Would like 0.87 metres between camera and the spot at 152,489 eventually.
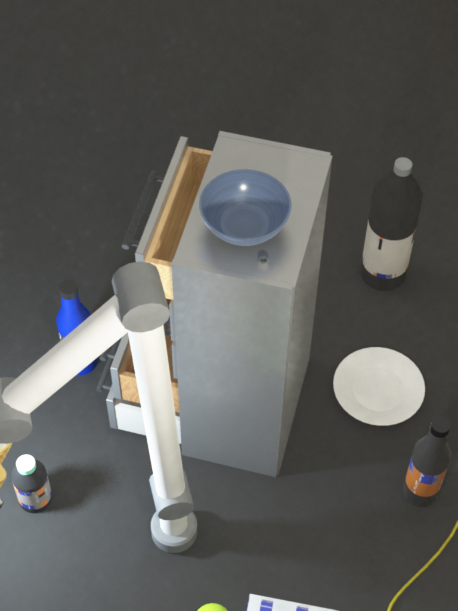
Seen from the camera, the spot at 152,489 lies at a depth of 1.86 metres.
